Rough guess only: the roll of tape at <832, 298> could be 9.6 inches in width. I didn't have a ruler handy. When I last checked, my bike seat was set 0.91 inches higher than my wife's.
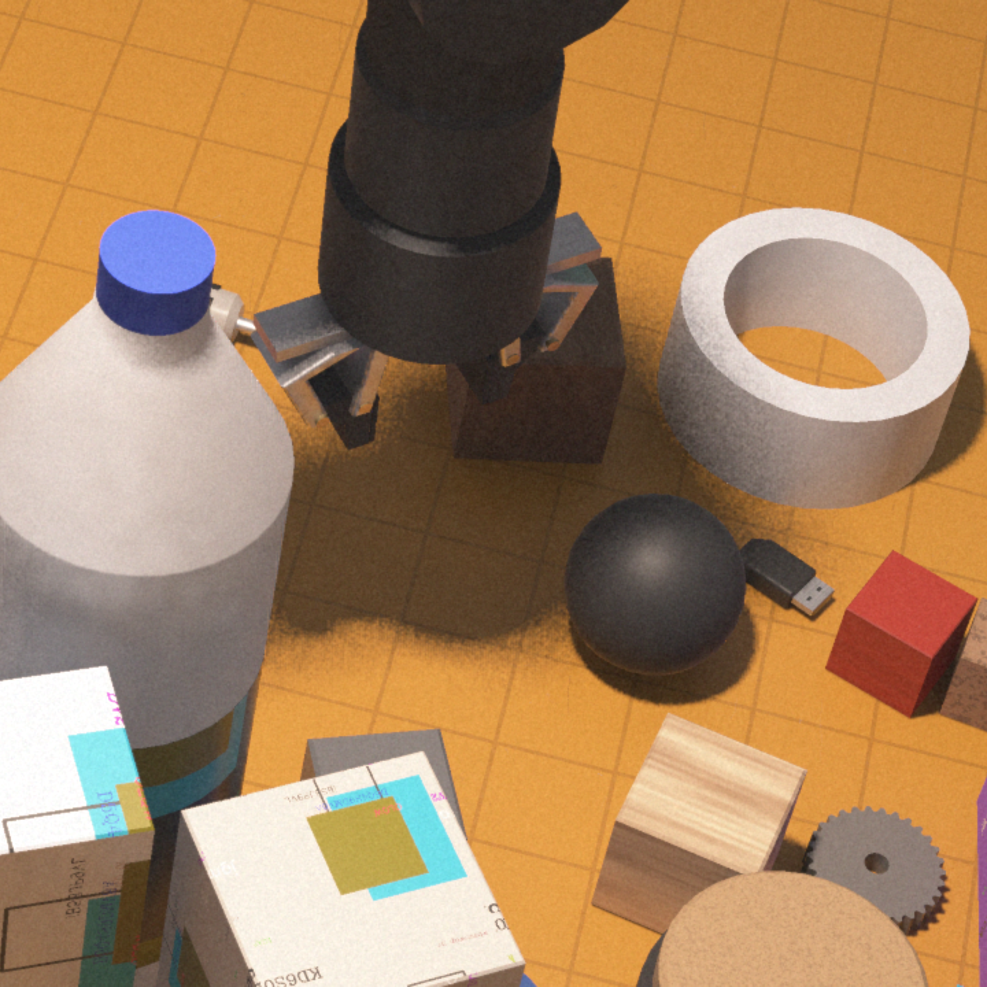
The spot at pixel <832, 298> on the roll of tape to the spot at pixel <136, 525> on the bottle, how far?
~19 inches.
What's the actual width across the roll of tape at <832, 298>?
~4.1 inches.
